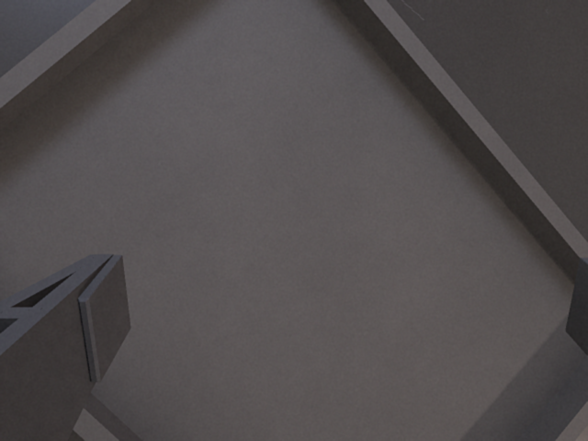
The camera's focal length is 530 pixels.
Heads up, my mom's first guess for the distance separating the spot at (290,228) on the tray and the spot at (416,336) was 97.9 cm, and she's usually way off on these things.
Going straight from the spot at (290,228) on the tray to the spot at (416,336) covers 6.6 cm.
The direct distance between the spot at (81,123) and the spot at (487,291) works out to 16.6 cm.
